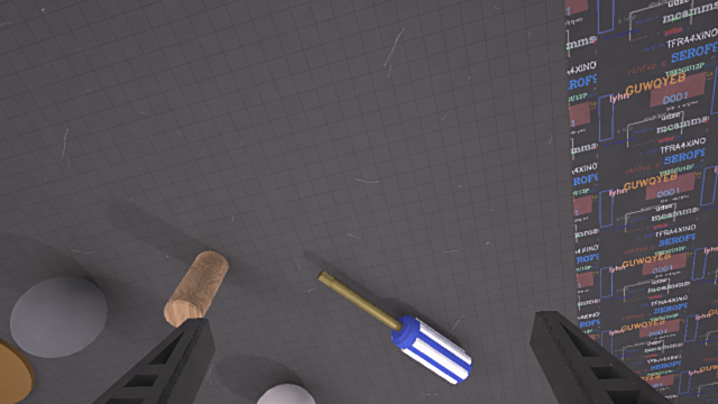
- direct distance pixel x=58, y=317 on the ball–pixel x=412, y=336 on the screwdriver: 0.245 m
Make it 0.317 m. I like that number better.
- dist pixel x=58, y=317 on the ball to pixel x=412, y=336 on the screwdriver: 0.245 m
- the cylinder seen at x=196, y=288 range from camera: 0.261 m
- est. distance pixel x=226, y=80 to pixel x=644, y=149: 1.1 m
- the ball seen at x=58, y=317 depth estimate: 0.269 m
